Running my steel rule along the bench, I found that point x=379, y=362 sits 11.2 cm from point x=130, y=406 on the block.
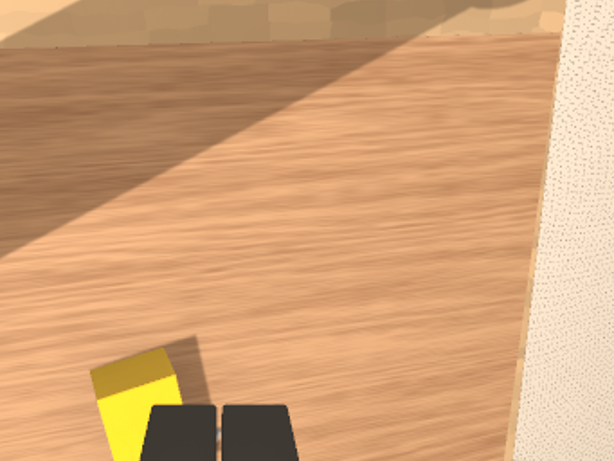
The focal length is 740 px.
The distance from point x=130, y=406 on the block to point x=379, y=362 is 11.2 cm.
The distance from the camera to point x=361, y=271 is 30.2 cm.
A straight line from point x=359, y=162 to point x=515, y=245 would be 8.7 cm long.
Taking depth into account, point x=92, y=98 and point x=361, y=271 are 12.7 cm apart.
